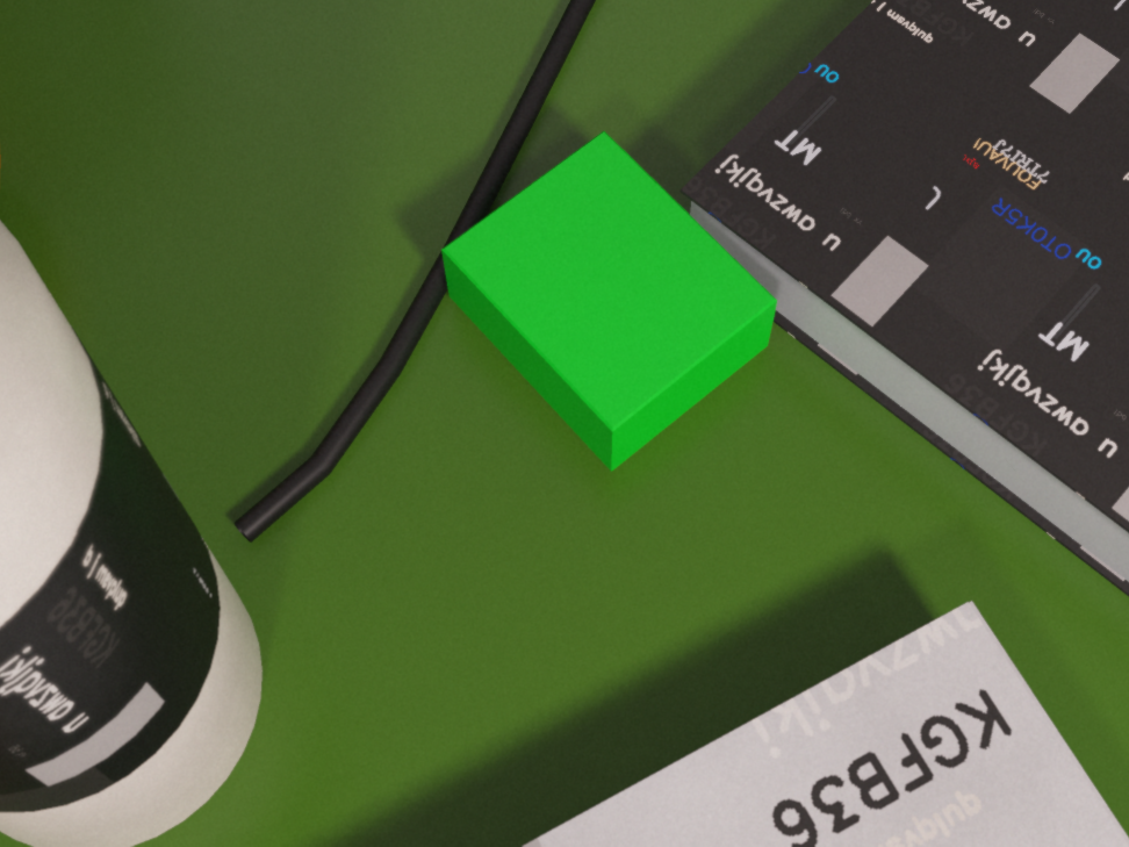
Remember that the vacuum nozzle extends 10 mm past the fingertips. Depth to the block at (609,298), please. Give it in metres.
0.326

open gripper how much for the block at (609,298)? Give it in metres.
0.054

